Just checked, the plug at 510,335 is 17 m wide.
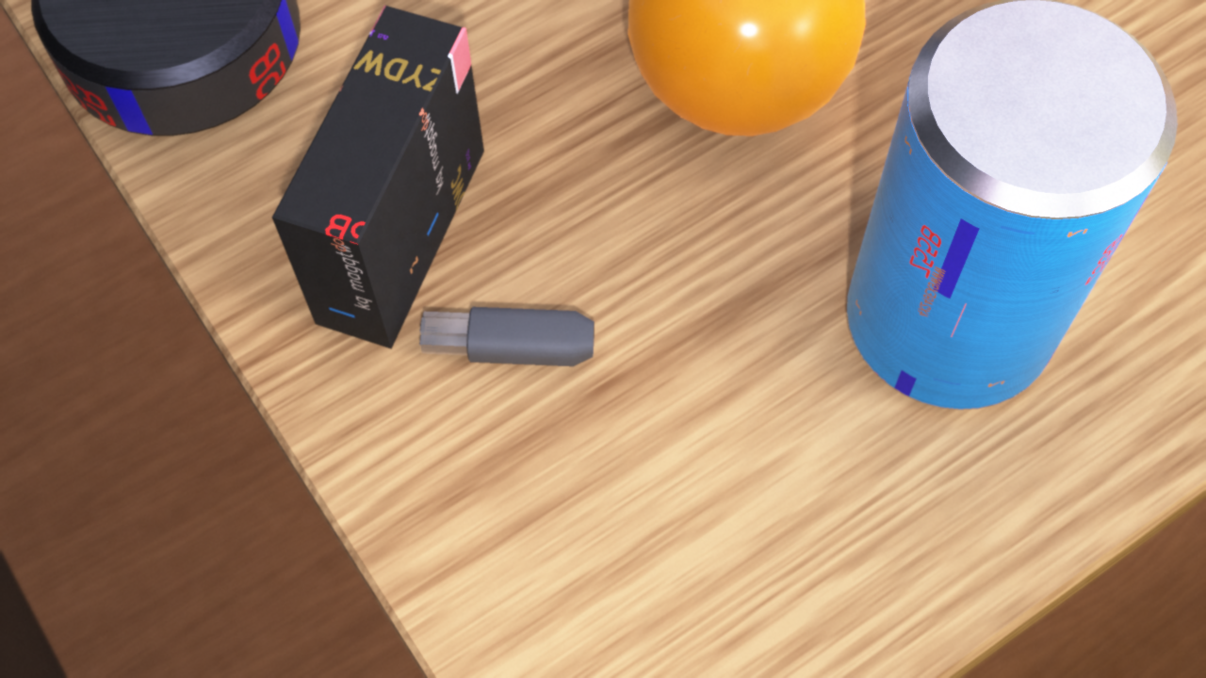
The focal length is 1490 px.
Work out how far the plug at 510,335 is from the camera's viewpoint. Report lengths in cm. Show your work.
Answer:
17 m can't be right, so I'll go by the picture.
True size ≈ 1.7 cm
Endpoints: (505, 362), (508, 308)
Apparent size = √((508 − 505)² + (362 − 308)²) = 54 px
Depth = focal length × true size / apparent size = 1490 × 1.7 / 54 = 46.9 cm
